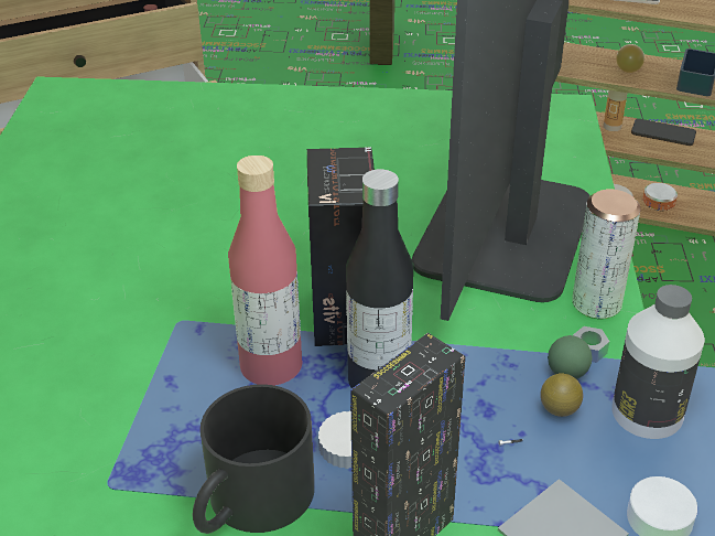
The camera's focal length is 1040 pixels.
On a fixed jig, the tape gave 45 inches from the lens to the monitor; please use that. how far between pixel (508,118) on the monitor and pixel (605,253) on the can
It comes to 7 inches.
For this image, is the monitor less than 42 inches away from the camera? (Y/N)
N
